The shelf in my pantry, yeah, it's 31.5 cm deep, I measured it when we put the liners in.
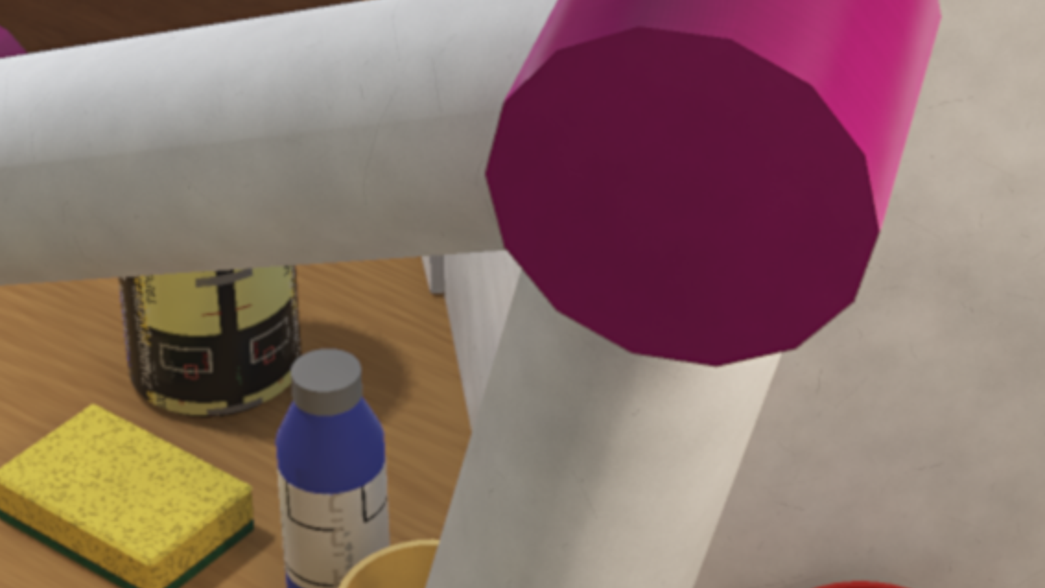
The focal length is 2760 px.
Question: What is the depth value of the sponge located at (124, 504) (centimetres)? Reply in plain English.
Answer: 125.6 cm or so.

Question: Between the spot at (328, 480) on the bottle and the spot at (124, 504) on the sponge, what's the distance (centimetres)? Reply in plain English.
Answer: It comes to 12.2 cm.

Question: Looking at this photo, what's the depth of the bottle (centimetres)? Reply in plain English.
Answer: Estimated at 118.7 cm.

